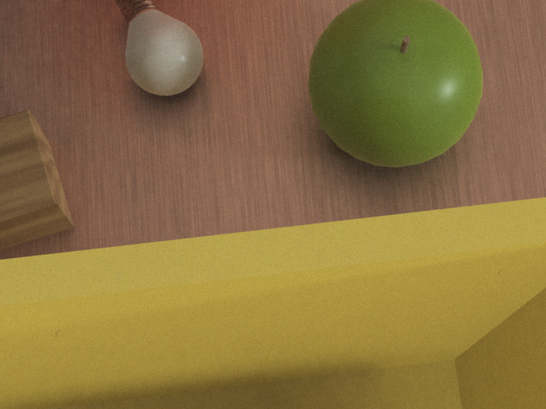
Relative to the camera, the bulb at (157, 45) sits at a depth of 17.6 inches.
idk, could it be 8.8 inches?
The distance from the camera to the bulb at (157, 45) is 17.6 inches.
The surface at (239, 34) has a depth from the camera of 18.9 inches.
